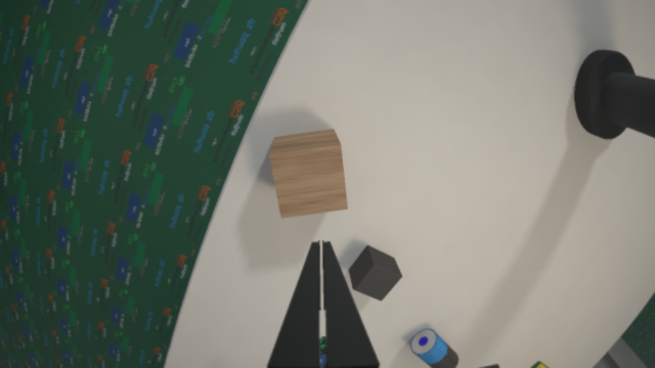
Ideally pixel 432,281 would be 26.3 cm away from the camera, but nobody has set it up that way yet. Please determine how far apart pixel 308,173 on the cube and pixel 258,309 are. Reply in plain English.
Just about 17.1 cm.
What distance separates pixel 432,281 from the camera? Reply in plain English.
Around 31.7 cm.
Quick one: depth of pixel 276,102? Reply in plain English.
About 24.3 cm from the camera.
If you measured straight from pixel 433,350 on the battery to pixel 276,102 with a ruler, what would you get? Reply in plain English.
Approximately 28.5 cm.
